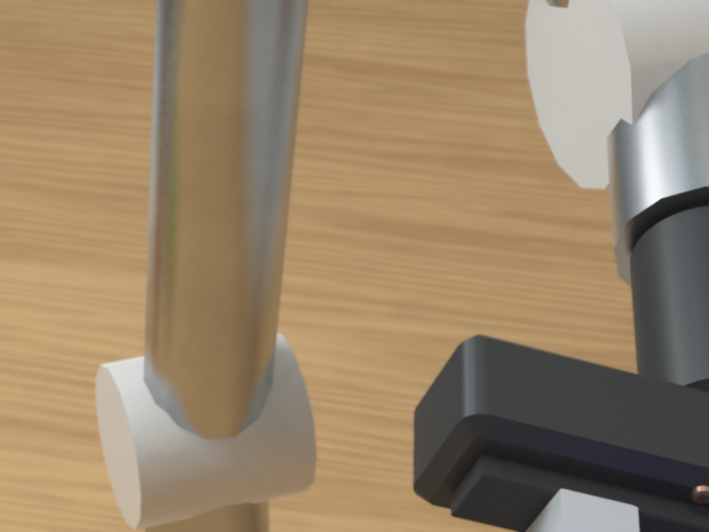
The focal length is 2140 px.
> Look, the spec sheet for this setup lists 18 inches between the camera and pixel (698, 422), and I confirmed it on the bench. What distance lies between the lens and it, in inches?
18
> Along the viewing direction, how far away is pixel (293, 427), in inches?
30.8
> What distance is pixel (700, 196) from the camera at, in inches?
19.7
